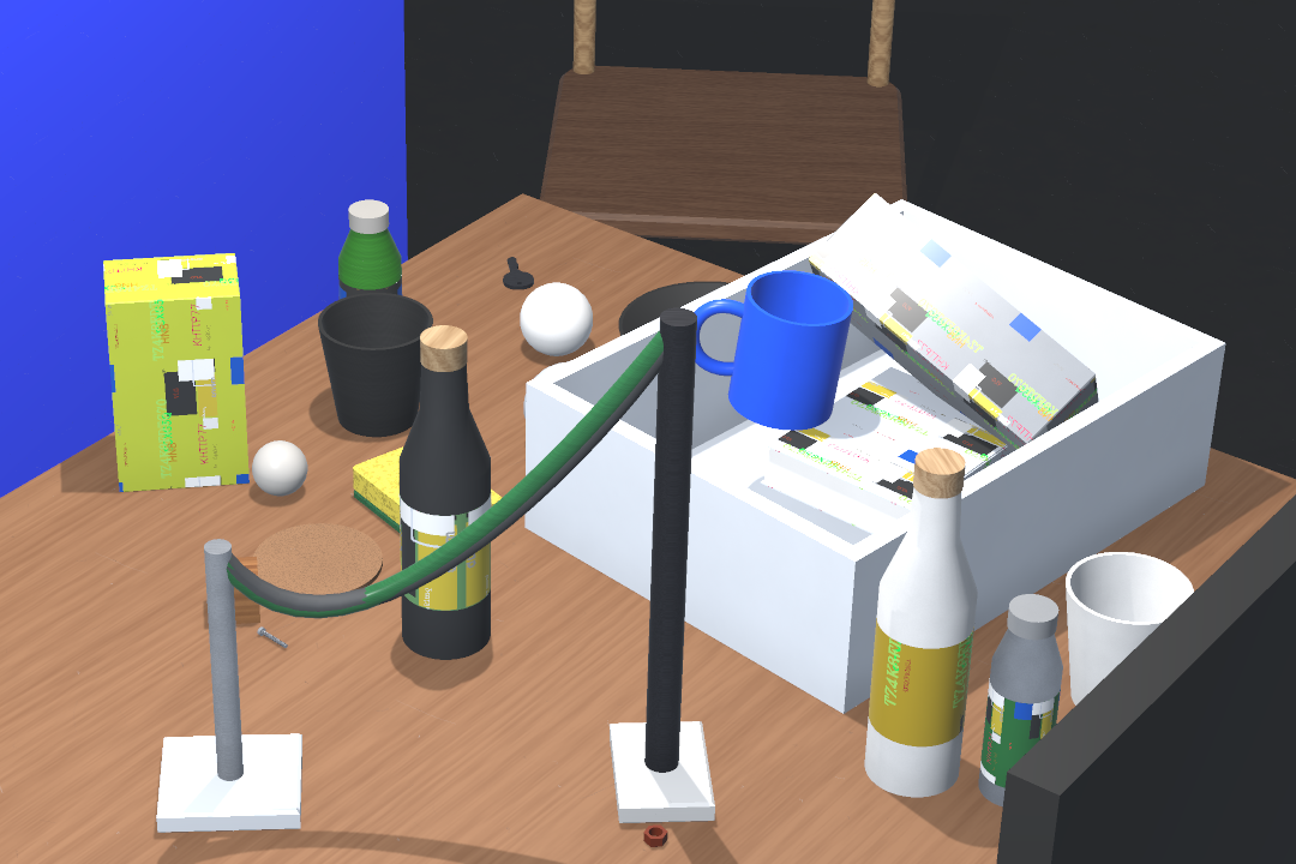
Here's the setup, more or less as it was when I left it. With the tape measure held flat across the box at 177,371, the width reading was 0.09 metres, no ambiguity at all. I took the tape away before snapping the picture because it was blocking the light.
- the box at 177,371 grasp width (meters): 0.09
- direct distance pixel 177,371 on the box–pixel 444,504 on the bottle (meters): 0.28
